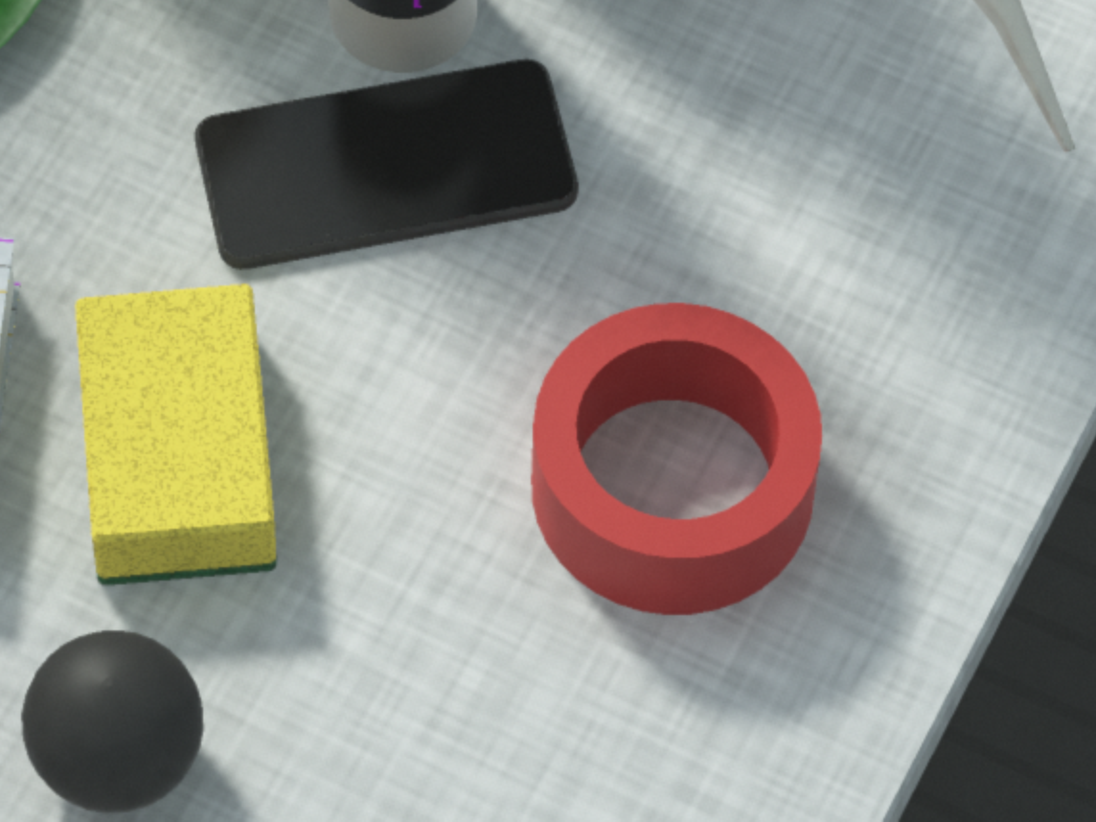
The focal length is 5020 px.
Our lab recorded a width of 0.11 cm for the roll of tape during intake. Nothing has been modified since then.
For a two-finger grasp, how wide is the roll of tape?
0.11 cm can't be right. It looks like about 0.11 m.
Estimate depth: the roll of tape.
1.91 m
